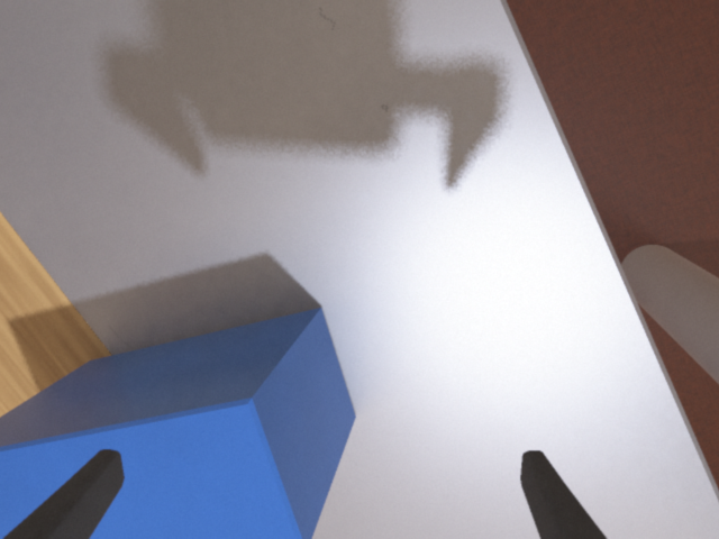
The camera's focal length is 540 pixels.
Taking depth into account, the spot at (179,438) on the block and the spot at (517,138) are 15 cm apart.
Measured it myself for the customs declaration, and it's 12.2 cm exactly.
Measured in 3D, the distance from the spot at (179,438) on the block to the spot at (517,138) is 12.2 cm.
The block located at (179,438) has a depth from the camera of 12.6 cm.
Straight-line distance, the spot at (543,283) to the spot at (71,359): 17.4 cm.
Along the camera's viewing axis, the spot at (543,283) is 16.6 cm out.
